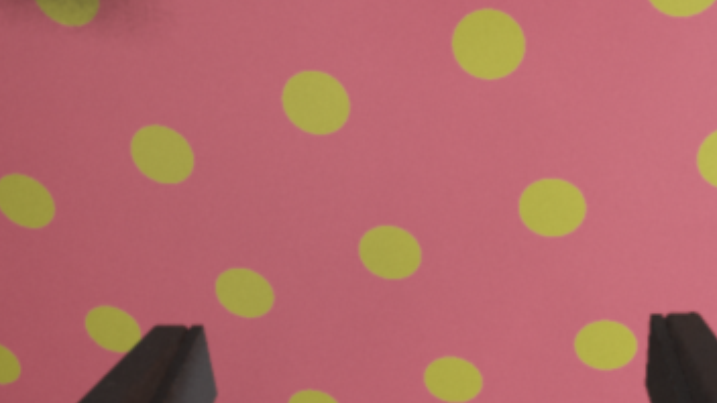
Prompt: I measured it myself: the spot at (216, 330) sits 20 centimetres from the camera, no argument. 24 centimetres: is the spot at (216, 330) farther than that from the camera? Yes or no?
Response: No

